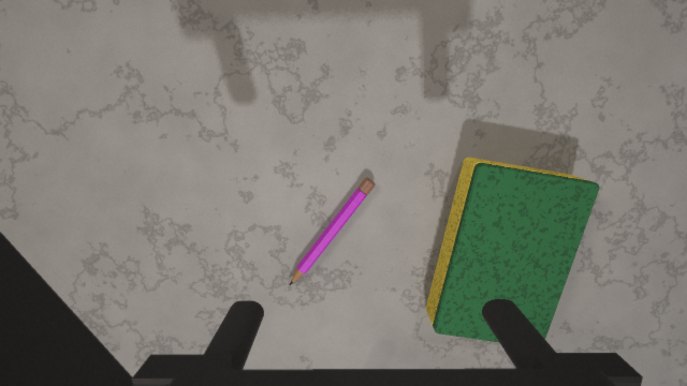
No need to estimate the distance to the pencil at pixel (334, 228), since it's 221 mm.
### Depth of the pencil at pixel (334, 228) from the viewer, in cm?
22.1

